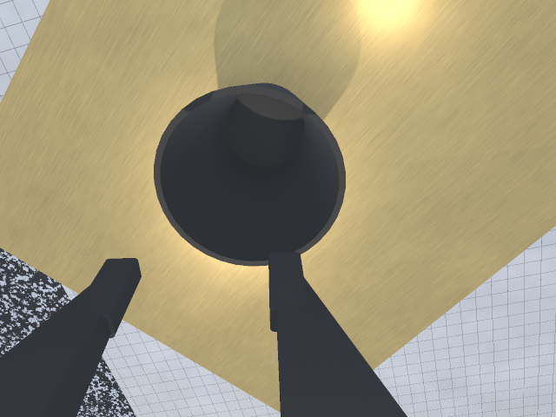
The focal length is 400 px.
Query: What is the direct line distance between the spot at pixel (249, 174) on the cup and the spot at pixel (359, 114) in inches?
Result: 3.4 in.
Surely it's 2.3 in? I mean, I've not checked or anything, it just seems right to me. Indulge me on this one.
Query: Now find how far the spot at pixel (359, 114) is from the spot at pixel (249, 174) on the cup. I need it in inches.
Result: 3.4 in.
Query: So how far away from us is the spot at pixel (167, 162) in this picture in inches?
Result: 7.4 in.
